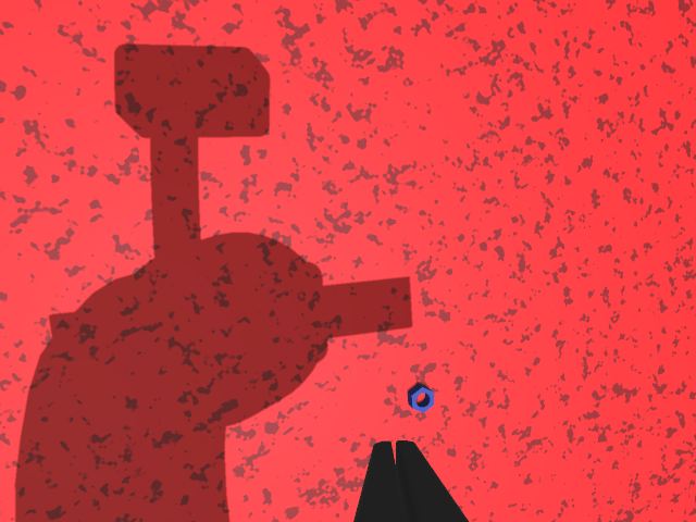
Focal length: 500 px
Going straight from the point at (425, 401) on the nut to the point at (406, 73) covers 0.134 metres.
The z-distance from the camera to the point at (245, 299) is 0.188 metres.
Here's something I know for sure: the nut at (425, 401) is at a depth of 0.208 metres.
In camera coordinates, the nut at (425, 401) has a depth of 0.208 metres.
